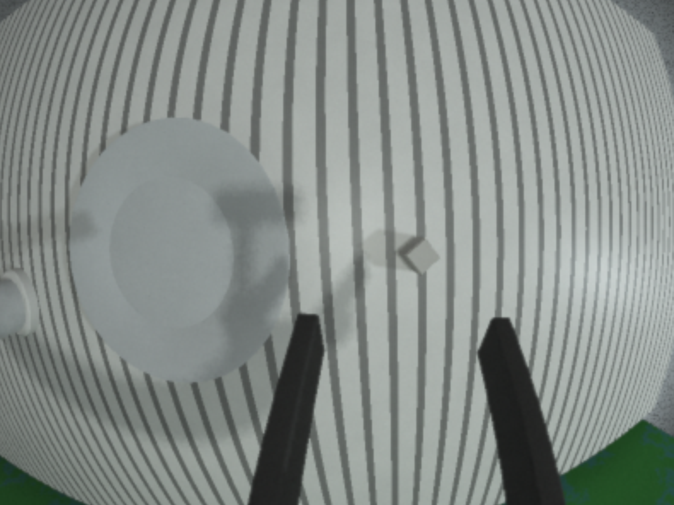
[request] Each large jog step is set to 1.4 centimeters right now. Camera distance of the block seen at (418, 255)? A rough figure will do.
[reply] The block seen at (418, 255) has a depth from the camera of 25 centimeters.
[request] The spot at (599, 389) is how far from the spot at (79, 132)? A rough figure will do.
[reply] Measured in 3D, the distance from the spot at (79, 132) to the spot at (599, 389) is 82 centimeters.
